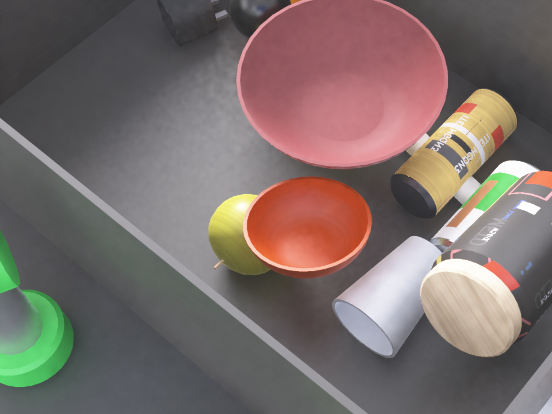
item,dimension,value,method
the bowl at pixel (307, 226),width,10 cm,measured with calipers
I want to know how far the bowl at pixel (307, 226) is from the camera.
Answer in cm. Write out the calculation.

Actual span = 10.0 cm, as given
Edges: (243, 227), (370, 227)
Span in the image = 370 - 243 = 127 px
Focal length ≈ 870 px
Distance from the camera = focal length × actual span / span in the image = 870 × 10.0 / 127 = 68.5 cm
